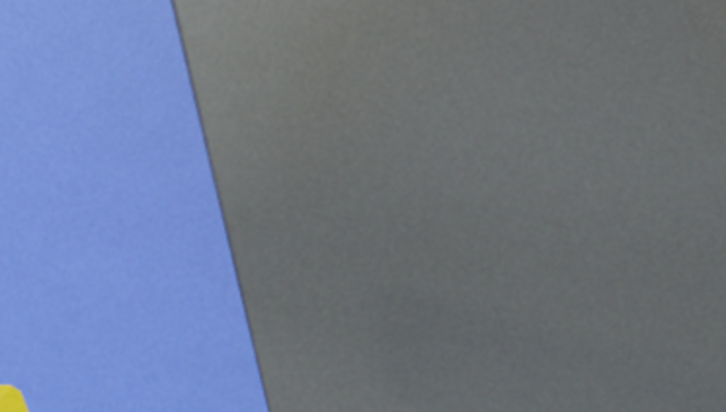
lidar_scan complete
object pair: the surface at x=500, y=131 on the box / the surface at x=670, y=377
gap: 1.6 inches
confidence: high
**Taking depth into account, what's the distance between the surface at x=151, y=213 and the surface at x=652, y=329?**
Around 4.9 inches

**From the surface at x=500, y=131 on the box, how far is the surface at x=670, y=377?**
1.6 inches

